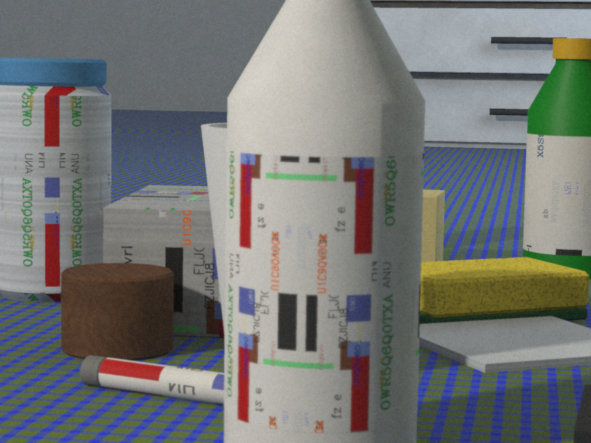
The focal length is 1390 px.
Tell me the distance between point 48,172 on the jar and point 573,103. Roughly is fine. 13 inches
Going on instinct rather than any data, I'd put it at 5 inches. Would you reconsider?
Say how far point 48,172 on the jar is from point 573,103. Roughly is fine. 13 inches
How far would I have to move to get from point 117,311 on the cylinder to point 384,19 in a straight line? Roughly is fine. 66 inches
